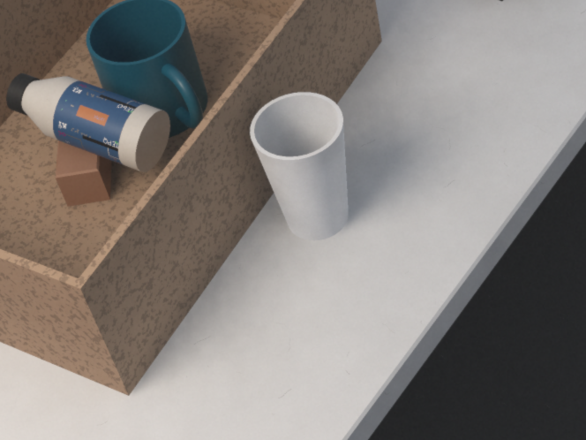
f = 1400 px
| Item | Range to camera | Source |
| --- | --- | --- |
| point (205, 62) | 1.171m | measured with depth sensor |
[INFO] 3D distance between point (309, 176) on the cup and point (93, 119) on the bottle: 0.18m
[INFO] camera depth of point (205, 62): 1.171m
